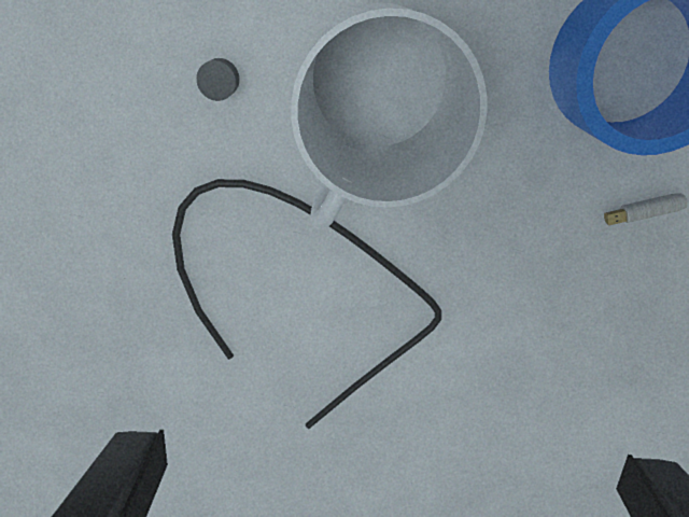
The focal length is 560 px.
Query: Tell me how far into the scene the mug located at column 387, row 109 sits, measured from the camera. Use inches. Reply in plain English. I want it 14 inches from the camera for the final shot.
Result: The z-distance from the camera to the mug located at column 387, row 109 is 14.1 inches.
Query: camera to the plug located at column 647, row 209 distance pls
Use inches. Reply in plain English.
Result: The z-distance from the camera to the plug located at column 647, row 209 is 14.8 inches.
